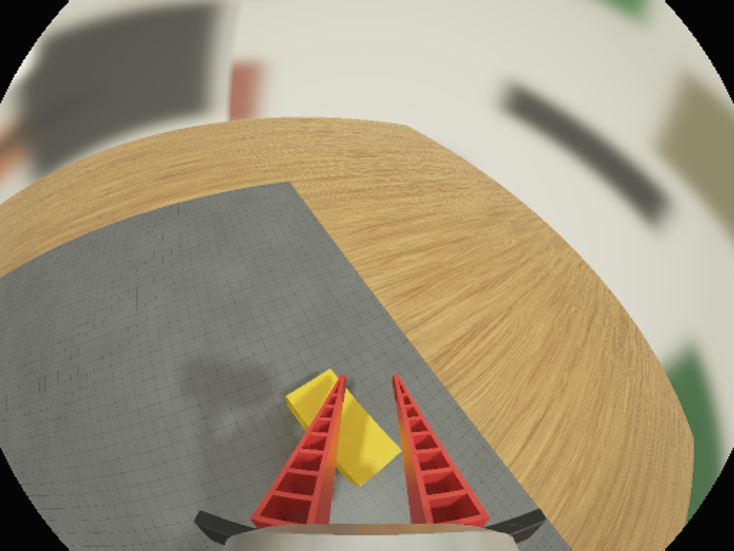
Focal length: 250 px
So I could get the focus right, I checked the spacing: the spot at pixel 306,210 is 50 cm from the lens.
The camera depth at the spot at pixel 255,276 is 35.8 cm.
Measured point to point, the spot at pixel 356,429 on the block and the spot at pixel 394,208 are 287.5 cm apart.
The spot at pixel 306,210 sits 50 cm from the camera.
